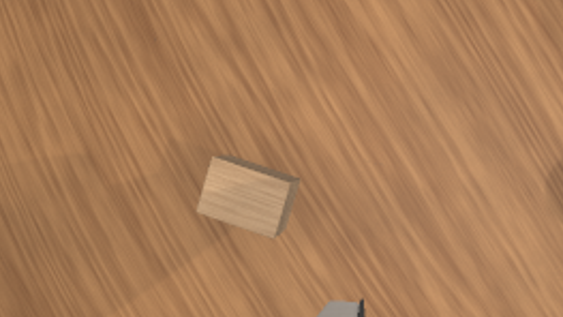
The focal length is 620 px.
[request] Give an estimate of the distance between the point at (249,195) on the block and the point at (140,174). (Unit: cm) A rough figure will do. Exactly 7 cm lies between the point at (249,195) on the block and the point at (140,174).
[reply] Based on your figure, 7 cm.
